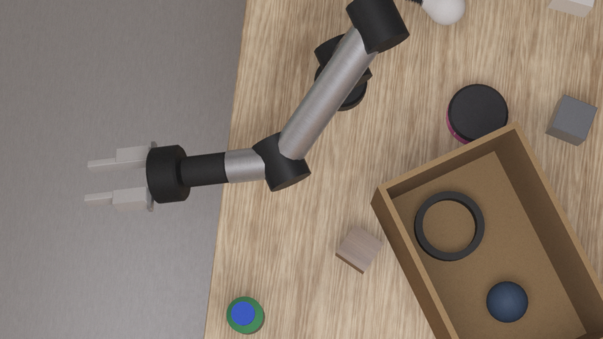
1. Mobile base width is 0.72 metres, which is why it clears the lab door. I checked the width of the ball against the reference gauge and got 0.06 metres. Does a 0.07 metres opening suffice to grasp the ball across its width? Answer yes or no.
yes
